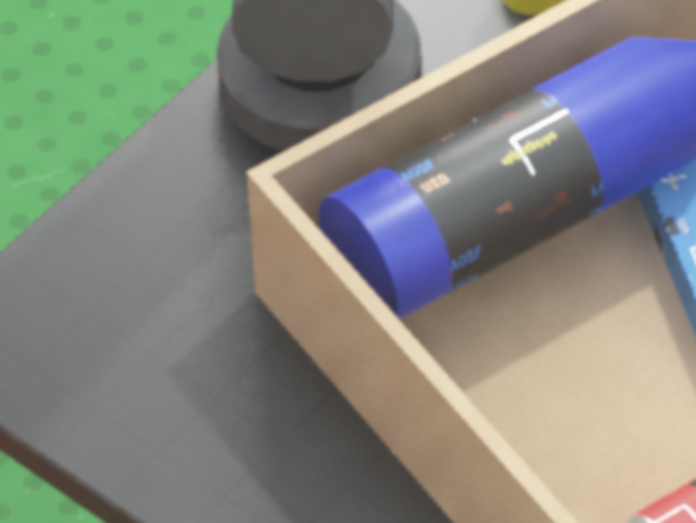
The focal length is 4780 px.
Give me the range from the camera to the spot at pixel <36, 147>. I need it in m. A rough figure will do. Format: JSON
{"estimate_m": 4.1}

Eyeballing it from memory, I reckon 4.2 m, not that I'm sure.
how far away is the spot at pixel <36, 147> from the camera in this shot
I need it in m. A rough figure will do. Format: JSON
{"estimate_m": 4.1}

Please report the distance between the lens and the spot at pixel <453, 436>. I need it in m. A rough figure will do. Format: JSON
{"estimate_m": 2.9}

